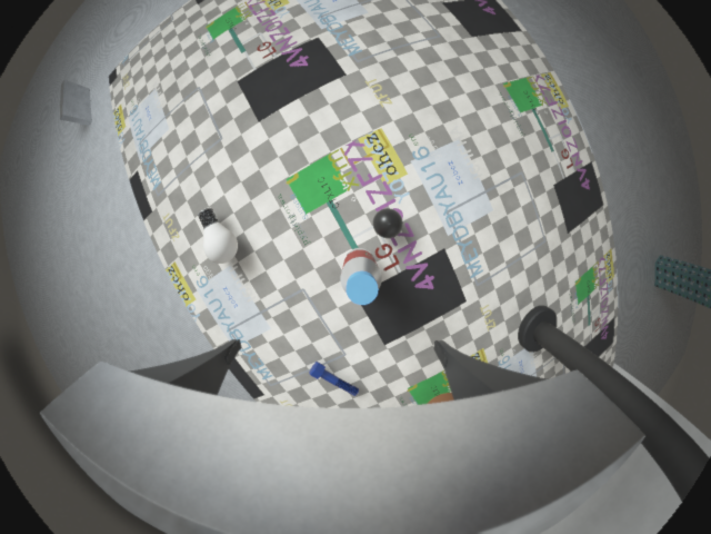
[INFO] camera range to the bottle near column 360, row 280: 23.1 cm
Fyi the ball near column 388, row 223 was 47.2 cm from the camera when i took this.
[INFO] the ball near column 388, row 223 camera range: 47.2 cm
